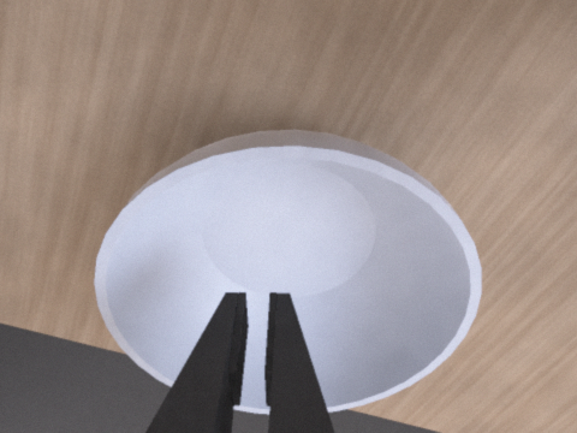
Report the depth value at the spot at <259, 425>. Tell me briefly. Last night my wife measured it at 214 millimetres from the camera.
The distance from the camera to the spot at <259, 425> is 214 millimetres.
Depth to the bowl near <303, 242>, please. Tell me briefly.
The distance from the camera to the bowl near <303, 242> is 148 millimetres.
